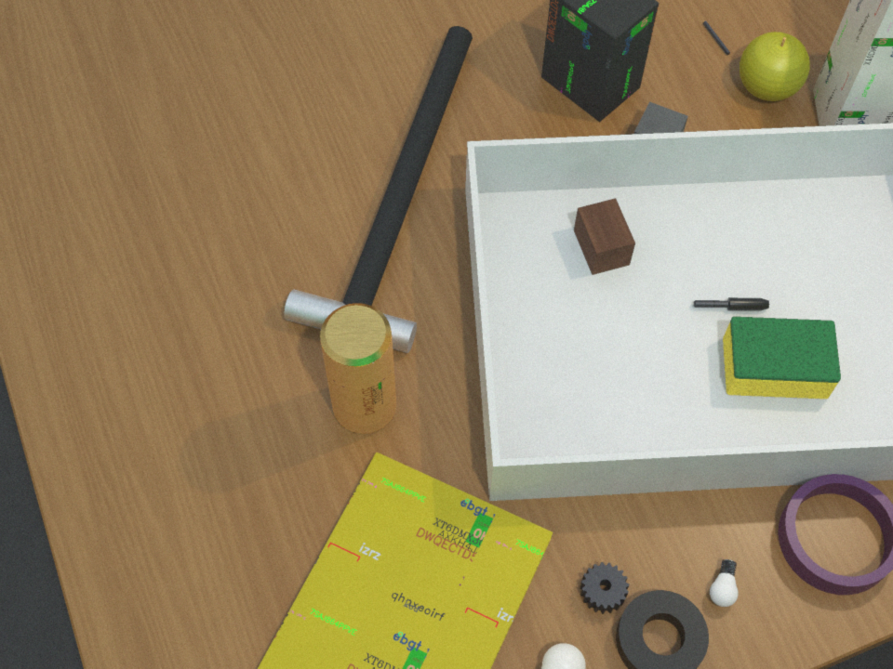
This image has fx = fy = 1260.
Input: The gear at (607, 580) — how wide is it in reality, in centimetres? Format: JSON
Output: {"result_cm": 3.5}
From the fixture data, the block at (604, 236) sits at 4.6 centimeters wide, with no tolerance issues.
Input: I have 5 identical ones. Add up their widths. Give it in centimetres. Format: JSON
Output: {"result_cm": 23}
